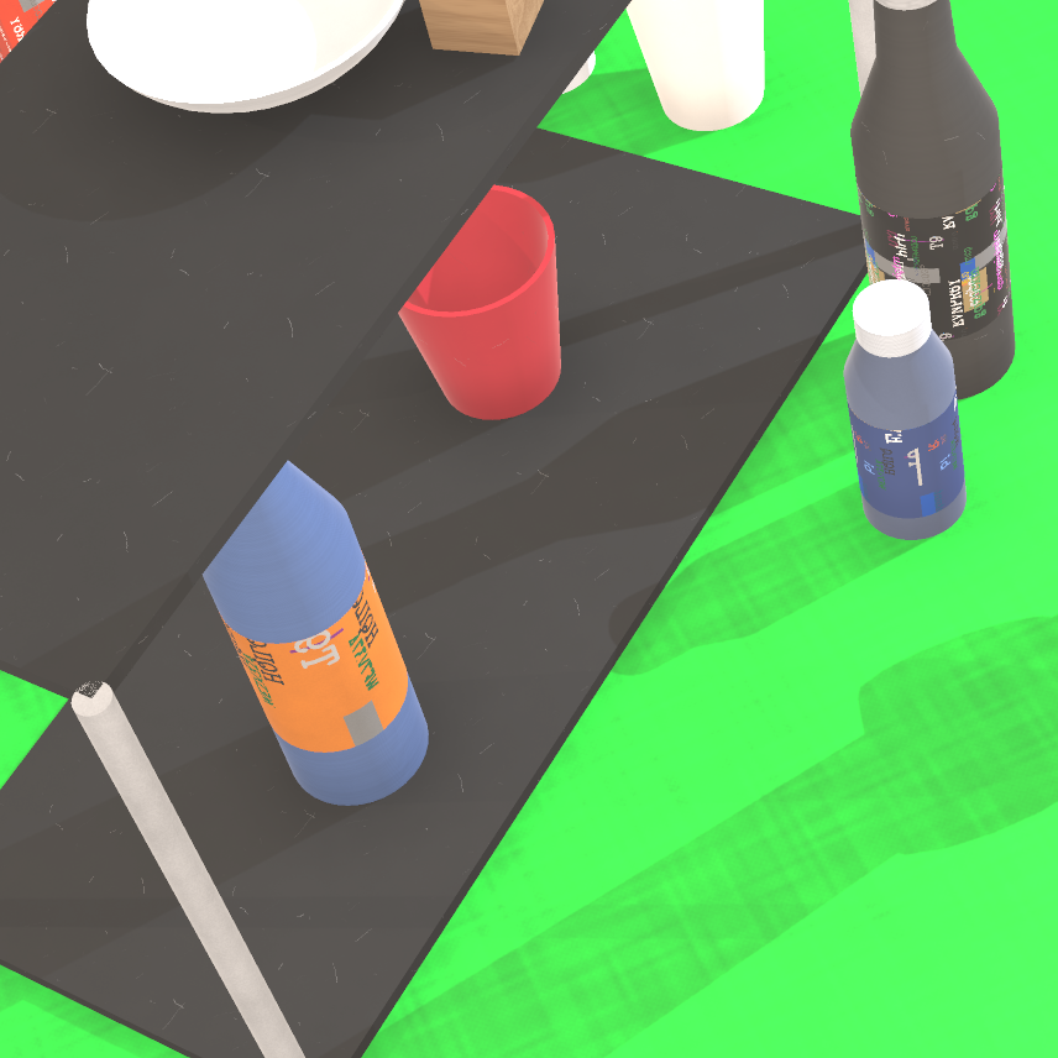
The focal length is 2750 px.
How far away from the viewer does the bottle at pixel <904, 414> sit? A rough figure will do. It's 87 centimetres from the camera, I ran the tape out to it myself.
87 centimetres.
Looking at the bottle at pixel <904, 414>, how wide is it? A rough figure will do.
3 centimetres
